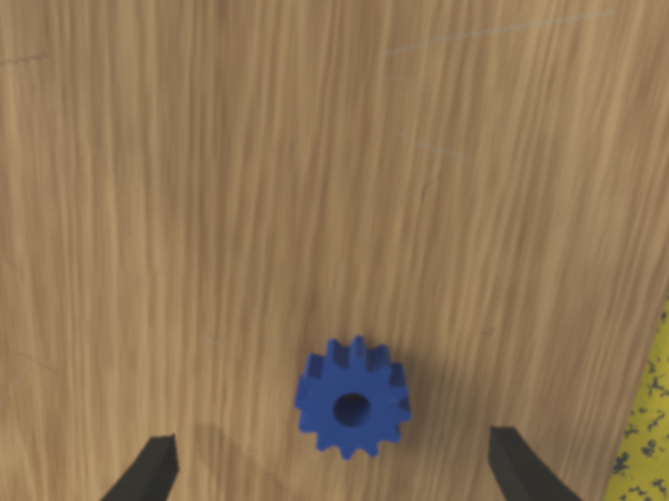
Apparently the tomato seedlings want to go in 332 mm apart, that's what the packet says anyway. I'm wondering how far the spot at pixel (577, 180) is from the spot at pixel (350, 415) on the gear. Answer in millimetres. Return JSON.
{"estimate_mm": 75}
